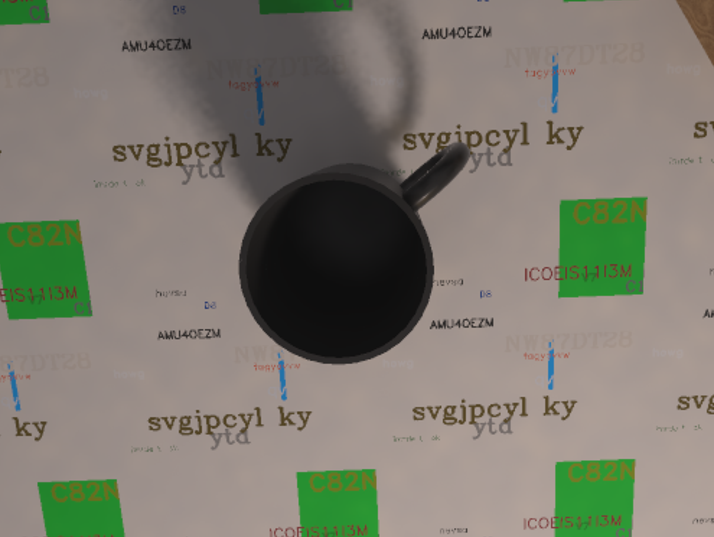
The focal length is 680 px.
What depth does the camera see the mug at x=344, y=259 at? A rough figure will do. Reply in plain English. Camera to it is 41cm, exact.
The camera is 41cm from the mug at x=344, y=259.

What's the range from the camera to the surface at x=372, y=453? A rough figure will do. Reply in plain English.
The camera is 44cm from the surface at x=372, y=453.

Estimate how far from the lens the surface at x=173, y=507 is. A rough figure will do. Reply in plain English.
45cm.

